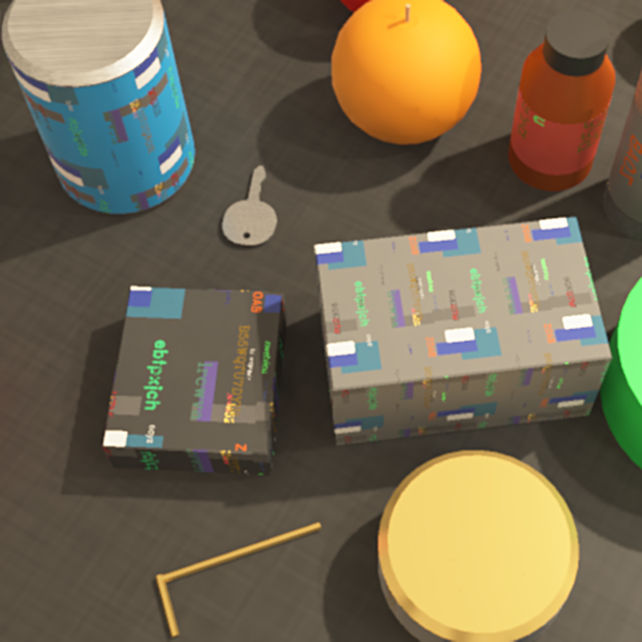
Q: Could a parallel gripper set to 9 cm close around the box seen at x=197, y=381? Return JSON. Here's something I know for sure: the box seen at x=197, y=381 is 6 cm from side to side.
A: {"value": true}
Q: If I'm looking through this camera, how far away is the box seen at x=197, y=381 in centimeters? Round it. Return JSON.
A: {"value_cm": 41}
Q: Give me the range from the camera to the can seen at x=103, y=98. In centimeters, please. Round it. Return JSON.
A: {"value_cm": 41}
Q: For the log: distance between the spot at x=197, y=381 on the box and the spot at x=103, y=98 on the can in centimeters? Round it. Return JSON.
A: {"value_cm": 11}
